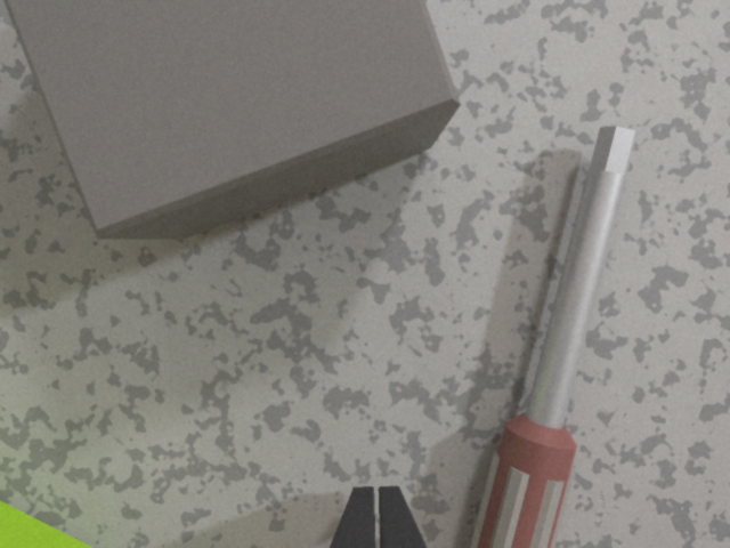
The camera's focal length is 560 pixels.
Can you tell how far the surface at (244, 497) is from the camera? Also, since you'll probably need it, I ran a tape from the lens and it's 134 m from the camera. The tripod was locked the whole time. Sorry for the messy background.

134 m can't be right. It looks like about 134 mm.

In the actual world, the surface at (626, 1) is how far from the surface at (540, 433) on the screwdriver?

About 99 mm, straight-line.

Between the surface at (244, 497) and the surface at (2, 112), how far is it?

Just about 107 mm.

